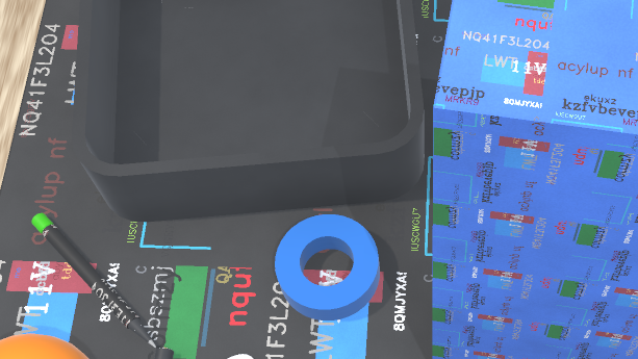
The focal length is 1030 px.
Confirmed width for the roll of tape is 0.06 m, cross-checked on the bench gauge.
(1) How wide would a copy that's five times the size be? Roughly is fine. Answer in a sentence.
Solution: That would be 0.3 m.
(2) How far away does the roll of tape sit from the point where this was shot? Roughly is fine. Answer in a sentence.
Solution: The roll of tape is at a depth of 0.6 m.
